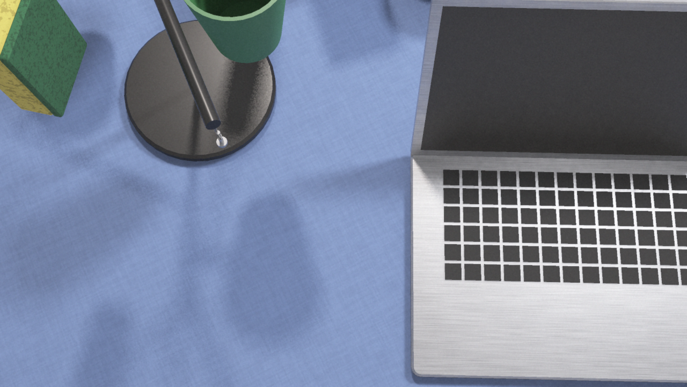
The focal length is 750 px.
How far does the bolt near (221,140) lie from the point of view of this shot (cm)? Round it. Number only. 49
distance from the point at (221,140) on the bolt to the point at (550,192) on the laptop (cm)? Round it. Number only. 39
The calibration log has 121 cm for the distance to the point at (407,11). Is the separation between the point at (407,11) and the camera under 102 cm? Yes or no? no
